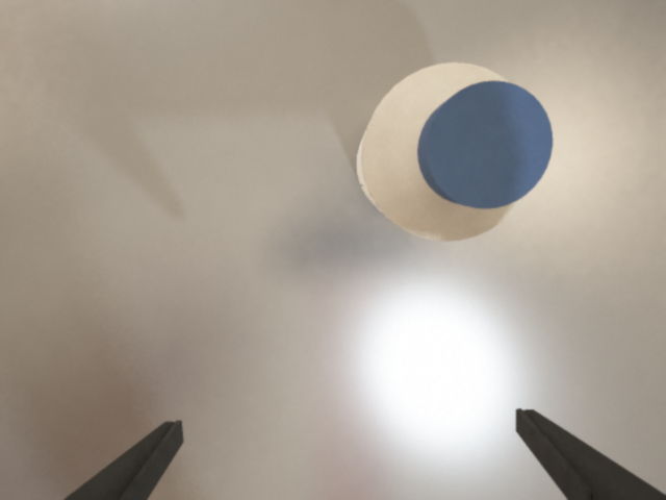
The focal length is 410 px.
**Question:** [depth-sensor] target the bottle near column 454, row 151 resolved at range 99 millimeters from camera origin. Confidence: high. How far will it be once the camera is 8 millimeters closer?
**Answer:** It works out to 91 millimeters.

